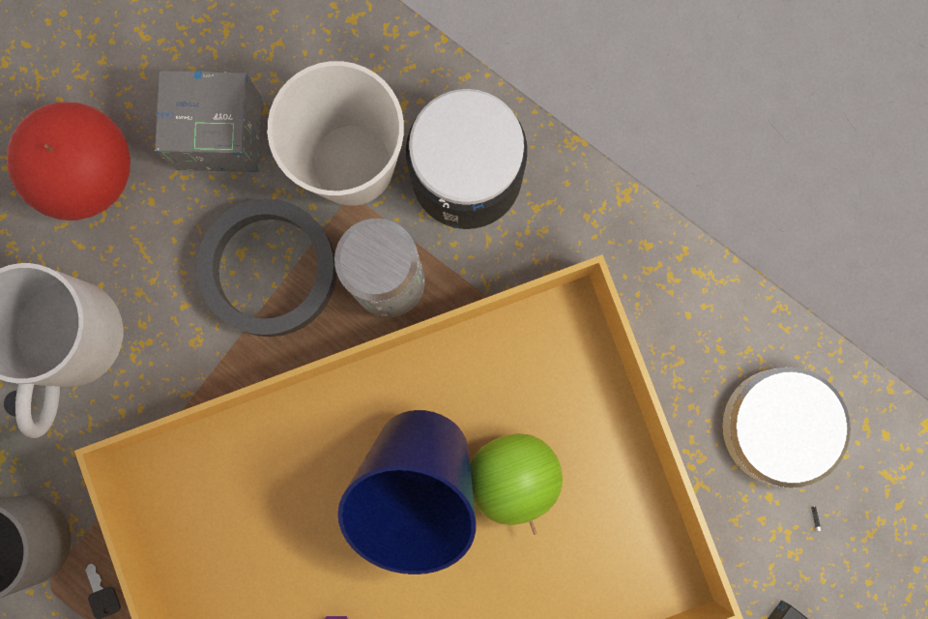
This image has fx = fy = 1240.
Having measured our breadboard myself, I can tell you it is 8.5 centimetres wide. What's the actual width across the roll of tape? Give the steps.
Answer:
Depth ~ 89.7 cm
Endpoints: (217, 219), (315, 317)
Span in the image = sqrt((315 - 217)**2 + (317 - 219)**2) = 139 px
Real span = depth * span in the image / focal length = 89.7 * 139 / 1240 = 10.1 cm
